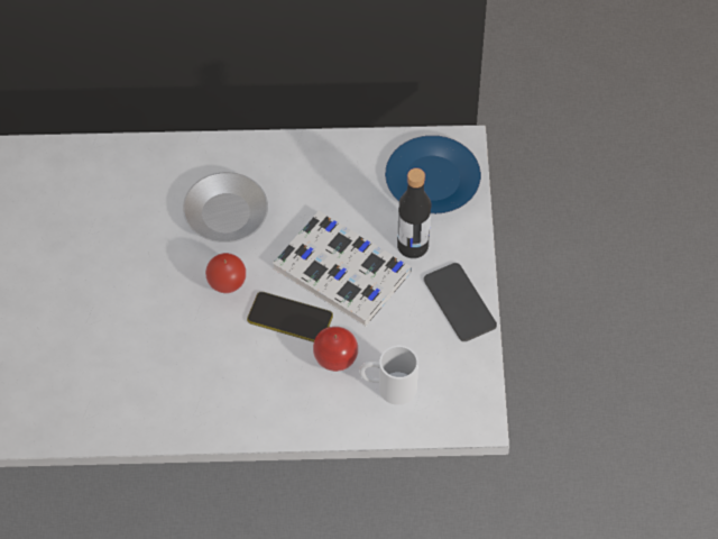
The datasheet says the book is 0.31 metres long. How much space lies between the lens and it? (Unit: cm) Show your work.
Physical size ~ 31.0 cm (your figure)
Opposite edges: (294, 238), (390, 297)
Apparent size = sqrt((390 - 294)**2 + (297 - 238)**2) = 113 px
Focal length ~ 2460 px
Distance = focal length * physical size / apparent size = 2460 * 31.0 / 113 = 674.9 cm
